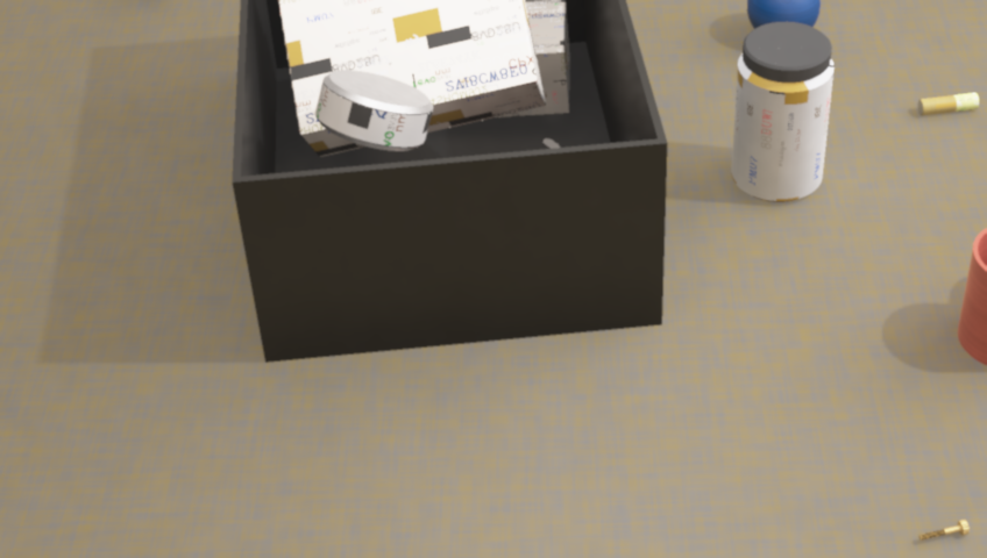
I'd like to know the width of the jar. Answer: About 2.8in
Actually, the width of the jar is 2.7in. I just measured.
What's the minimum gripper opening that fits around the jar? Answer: 2.7in
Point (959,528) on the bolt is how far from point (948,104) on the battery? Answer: About 18in
